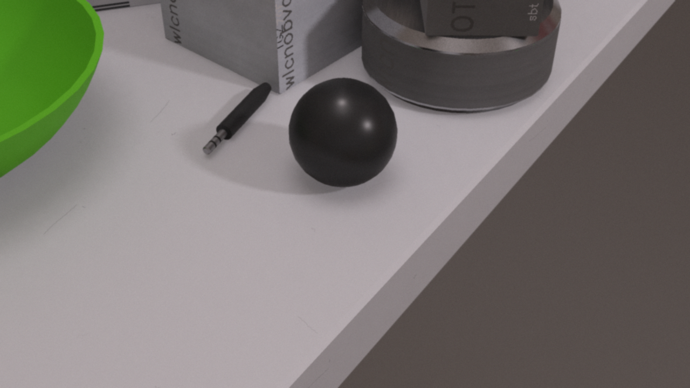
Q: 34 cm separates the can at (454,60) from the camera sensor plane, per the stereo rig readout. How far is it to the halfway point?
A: That comes to 17 cm.
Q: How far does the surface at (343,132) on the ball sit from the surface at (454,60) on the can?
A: I get 7.1 cm.
